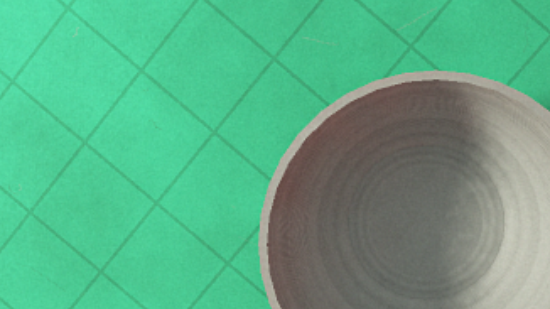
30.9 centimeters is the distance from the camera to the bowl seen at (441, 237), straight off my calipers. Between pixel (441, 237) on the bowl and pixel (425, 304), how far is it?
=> 3.6 centimeters.
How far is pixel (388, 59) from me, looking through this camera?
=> 31.2 centimeters.
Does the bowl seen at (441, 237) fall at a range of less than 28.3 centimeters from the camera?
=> No.
